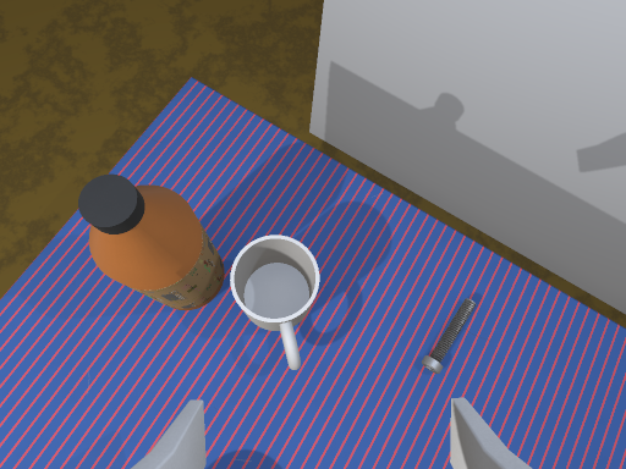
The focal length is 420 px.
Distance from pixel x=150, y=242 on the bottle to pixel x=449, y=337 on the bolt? 282 millimetres
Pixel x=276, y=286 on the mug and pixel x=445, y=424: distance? 200 millimetres
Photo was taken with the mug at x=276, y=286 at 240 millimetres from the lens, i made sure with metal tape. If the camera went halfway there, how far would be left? 120 millimetres
